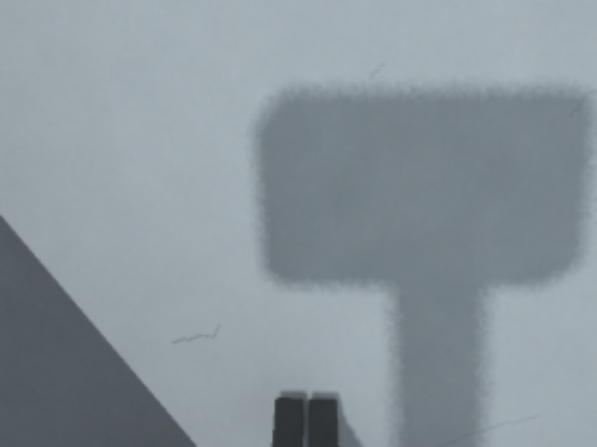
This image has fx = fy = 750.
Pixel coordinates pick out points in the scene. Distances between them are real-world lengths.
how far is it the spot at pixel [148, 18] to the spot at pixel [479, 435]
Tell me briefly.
Roughly 10.4cm.
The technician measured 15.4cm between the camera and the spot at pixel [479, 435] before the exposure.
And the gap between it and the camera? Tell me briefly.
The depth is 15.4cm.
